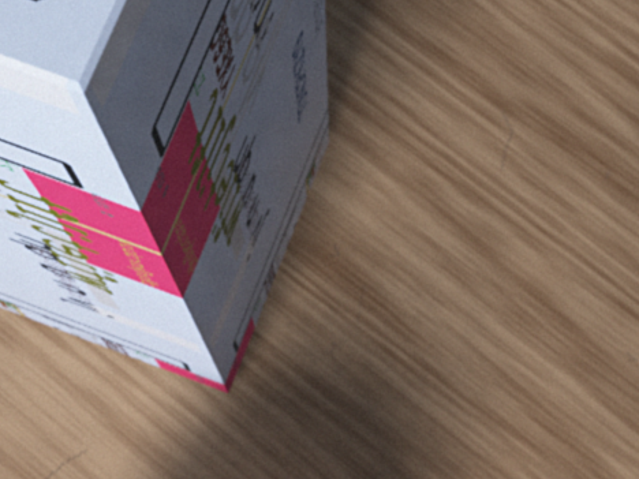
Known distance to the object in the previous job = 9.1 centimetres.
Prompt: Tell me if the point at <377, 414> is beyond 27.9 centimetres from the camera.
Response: yes

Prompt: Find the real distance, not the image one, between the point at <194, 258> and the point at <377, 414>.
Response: 11.8 centimetres

